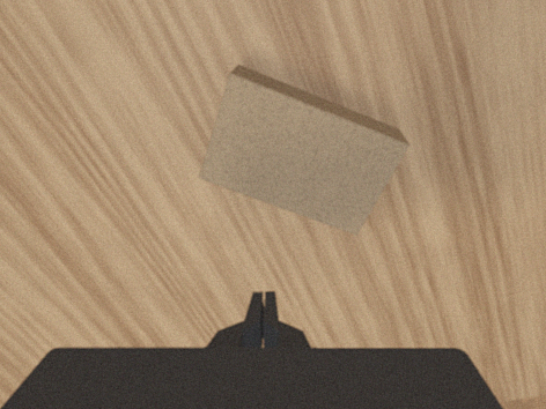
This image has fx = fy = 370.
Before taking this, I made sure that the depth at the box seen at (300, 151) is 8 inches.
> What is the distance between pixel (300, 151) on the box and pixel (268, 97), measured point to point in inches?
1.3
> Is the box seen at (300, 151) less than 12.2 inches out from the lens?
yes
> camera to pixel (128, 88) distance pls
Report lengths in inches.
8.8
